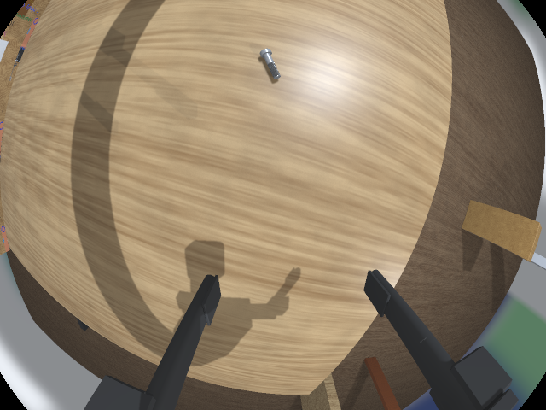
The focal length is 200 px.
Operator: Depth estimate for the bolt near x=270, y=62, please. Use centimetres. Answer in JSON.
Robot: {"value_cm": 12.7}
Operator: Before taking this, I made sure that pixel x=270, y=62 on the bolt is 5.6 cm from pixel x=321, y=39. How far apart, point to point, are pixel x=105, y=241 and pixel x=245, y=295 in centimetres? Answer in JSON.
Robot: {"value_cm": 16.8}
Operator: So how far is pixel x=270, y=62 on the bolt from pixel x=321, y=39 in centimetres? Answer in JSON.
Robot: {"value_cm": 5.6}
